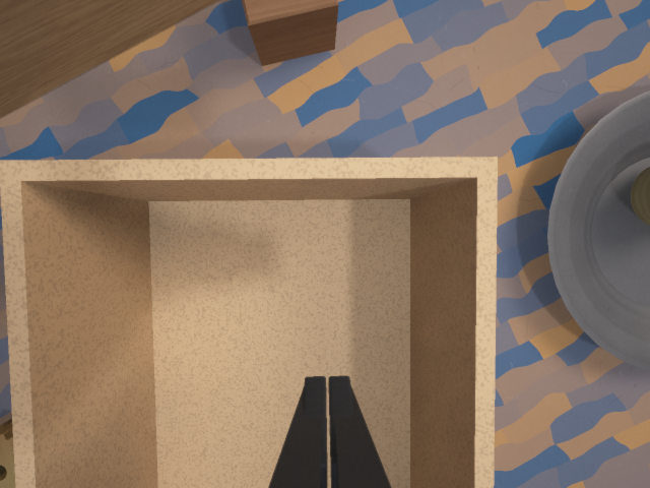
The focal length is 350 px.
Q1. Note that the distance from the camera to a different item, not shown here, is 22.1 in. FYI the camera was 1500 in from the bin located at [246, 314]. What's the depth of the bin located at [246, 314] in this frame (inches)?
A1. It looks closer to 7.2 in, so I'd double-check that 1500 in.

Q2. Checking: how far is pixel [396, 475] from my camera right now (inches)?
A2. 7.4 in.

